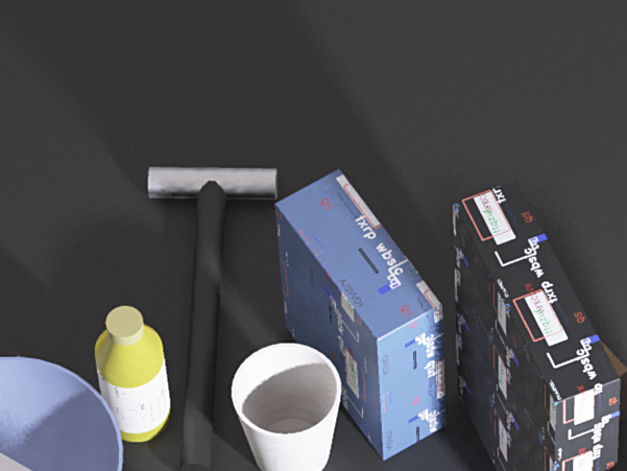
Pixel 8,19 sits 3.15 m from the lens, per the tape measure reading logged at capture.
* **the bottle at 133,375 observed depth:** 2.89 m
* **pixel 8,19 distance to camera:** 3.15 m
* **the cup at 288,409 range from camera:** 2.96 m
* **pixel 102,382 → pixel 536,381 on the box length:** 0.33 m
